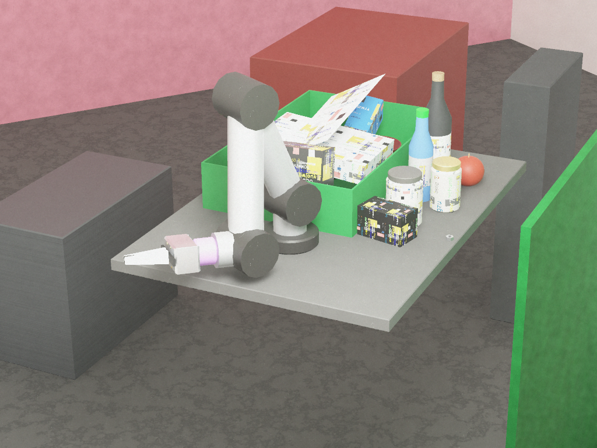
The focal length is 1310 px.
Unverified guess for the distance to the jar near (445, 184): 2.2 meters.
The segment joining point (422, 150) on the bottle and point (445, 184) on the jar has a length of 0.11 meters.
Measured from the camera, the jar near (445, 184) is 3.13 meters away.
